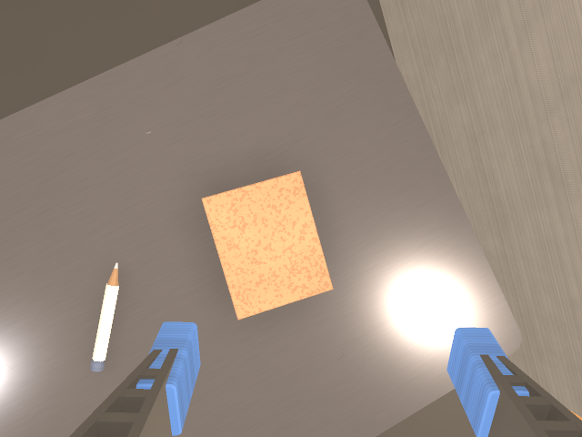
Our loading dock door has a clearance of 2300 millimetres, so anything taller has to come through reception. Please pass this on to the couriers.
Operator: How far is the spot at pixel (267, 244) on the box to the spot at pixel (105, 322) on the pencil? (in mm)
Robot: 151 millimetres
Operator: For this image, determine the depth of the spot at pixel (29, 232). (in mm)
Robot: 358 millimetres
